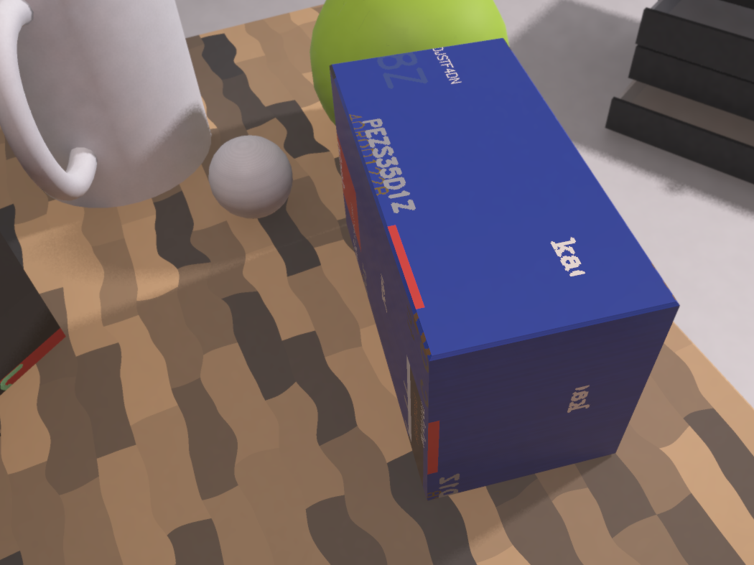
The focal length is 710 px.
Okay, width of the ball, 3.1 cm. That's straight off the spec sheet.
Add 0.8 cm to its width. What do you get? That comes to 3.9 cm.
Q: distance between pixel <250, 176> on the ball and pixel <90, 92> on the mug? It comes to 6.3 cm.
